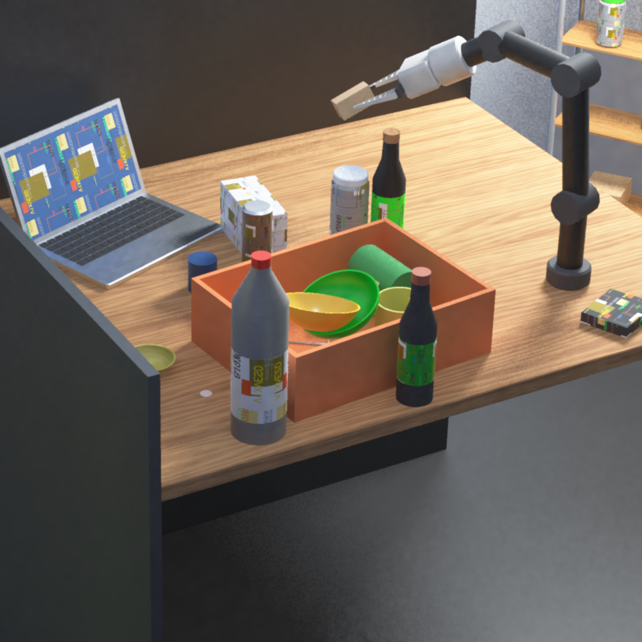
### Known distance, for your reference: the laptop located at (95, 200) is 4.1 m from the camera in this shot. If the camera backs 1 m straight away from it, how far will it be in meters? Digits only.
5.1

